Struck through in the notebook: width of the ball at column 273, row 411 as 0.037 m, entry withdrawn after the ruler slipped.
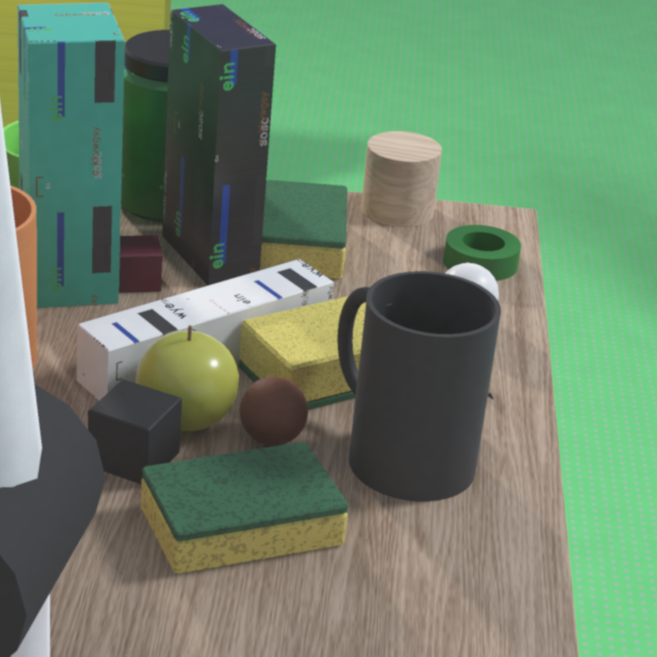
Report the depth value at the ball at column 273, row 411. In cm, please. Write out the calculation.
Real span ~ 4.2 cm
Edge pixels: (249, 387), (297, 435)
Apparent span = sqrt((297 - 249)**2 + (435 - 387)**2) = 68 px
Focal length ~ 1650 px
Depth = focal length * real span / apparent span = 1650 * 4.2 / 68 = 101.9 cm
